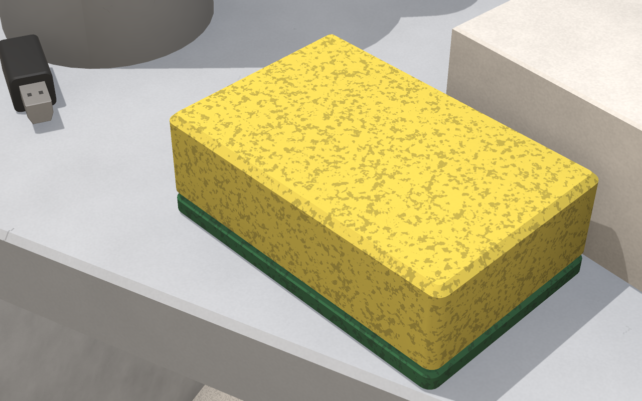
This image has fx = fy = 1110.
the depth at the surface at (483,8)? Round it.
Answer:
41 centimeters
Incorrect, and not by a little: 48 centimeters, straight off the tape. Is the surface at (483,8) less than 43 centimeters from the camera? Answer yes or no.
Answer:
no
